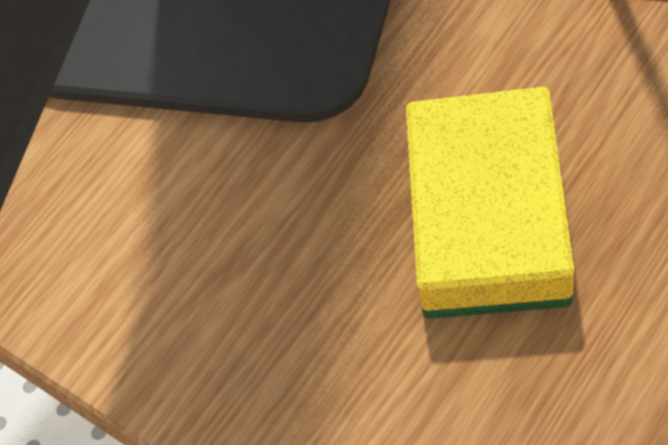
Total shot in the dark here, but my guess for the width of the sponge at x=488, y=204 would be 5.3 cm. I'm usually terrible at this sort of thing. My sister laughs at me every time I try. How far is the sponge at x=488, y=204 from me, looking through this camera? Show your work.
Real size ≈ 5.8 cm
Endpoints: (413, 211), (564, 196)
Apparent size = √((564 − 413)² + (211 − 196)²) = 152 px
Focal length ≈ 1180 px
Depth = focal length × real size ÷ apparent size = 1180 × 5.8 ÷ 152 = 45.0 cm
